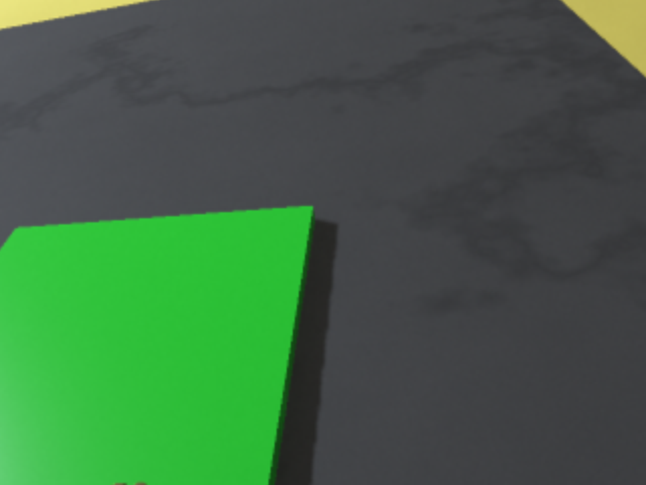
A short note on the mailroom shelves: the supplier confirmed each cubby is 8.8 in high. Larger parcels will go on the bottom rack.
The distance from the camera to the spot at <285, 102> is 10.7 in.
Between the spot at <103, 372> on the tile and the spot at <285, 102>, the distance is 5.9 in.
